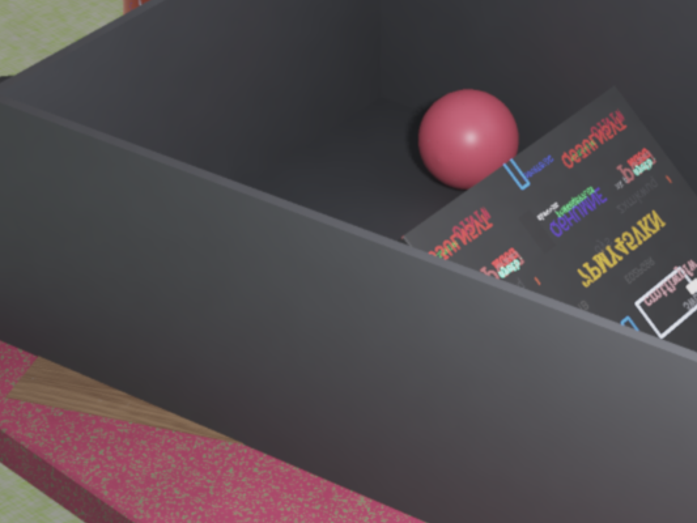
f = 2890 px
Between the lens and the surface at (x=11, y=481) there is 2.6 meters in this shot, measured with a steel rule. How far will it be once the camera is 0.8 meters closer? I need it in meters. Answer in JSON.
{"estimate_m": 1.8}
